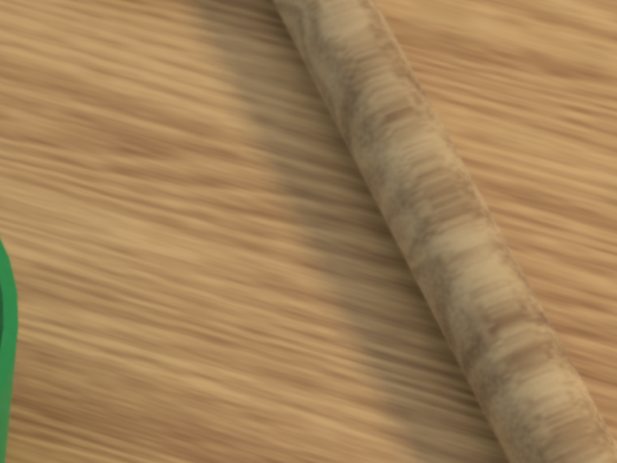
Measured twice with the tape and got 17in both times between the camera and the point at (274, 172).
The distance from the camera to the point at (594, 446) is 14.7in.
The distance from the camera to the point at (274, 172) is 17in.
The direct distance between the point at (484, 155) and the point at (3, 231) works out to 5in.
